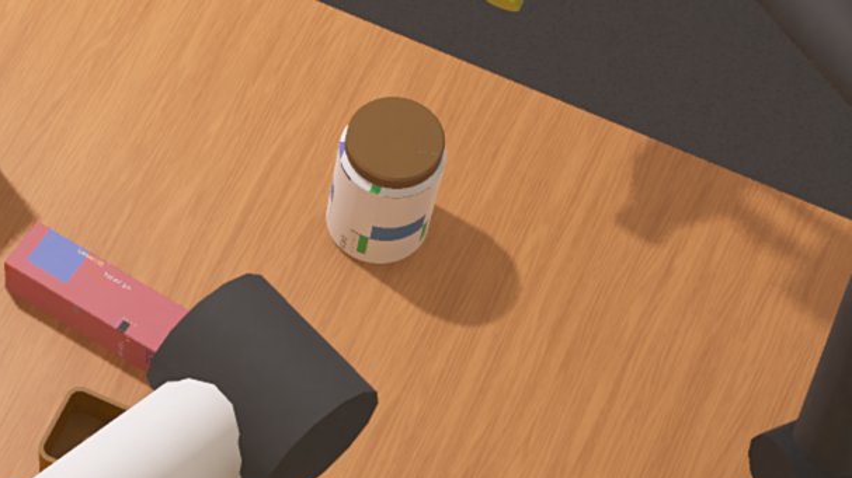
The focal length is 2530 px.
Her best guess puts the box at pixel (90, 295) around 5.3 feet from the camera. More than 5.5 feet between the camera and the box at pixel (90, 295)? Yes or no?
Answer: Yes
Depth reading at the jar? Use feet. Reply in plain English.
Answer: In camera coordinates, the jar has a depth of 6.3 feet.
